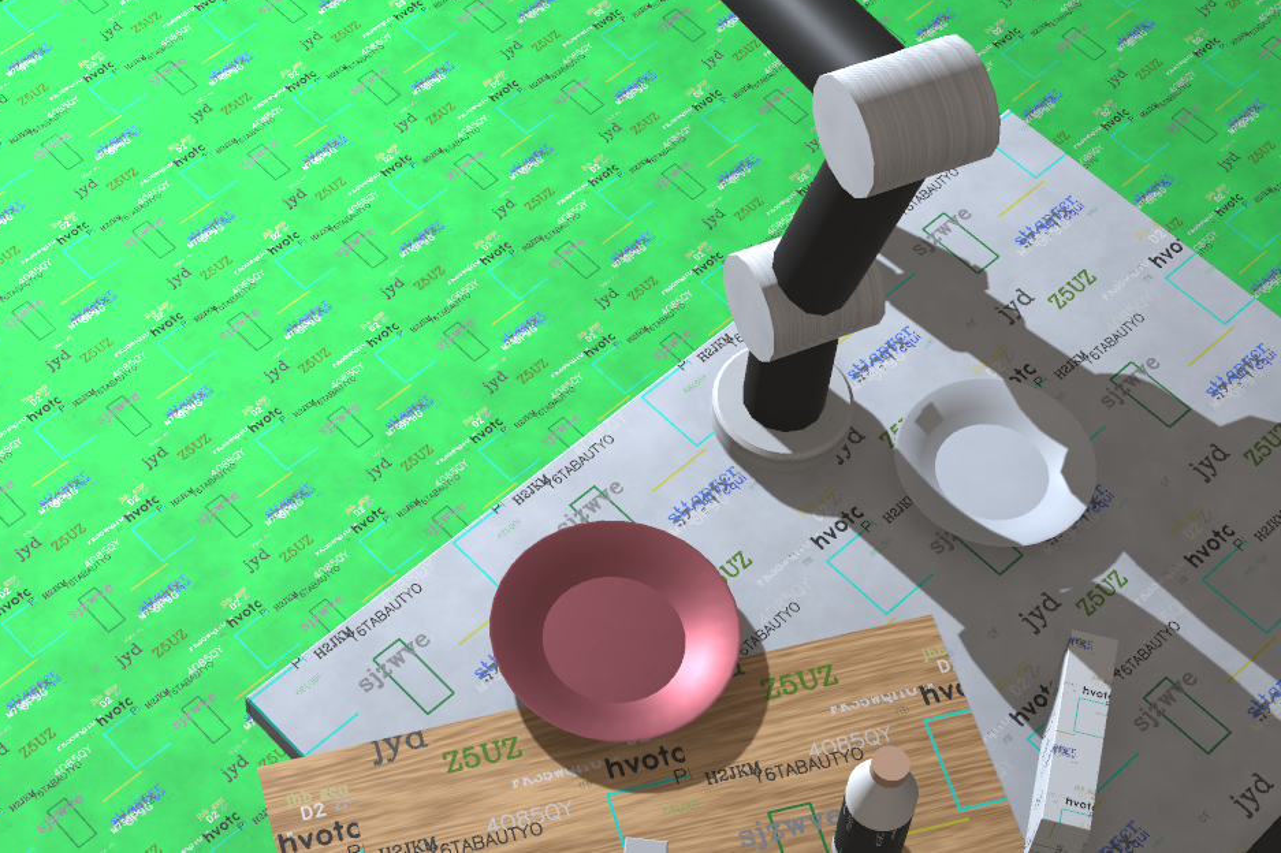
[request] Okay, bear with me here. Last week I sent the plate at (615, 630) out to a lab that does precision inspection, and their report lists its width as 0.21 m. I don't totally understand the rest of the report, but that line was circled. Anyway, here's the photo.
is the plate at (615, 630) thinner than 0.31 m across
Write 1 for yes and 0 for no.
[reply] 1
